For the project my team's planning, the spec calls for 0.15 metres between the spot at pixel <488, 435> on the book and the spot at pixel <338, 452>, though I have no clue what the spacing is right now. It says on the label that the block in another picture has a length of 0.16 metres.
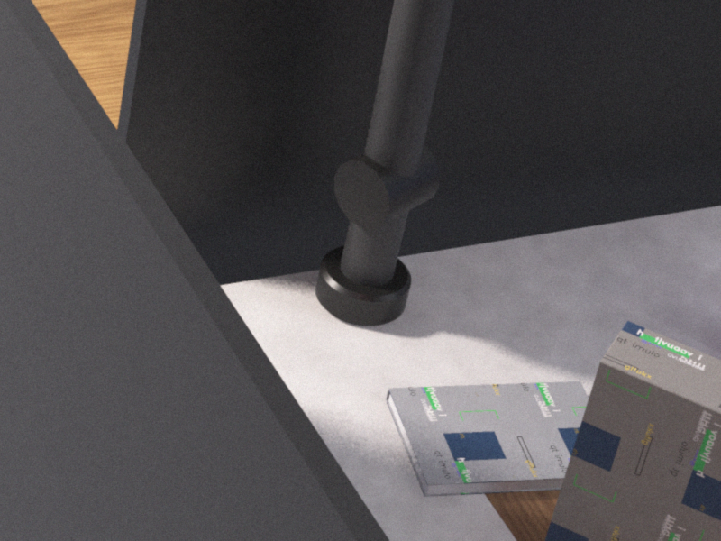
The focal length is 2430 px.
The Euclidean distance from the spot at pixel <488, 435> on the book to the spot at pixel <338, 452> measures 0.13 metres.
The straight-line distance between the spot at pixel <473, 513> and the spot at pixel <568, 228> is 0.53 metres.
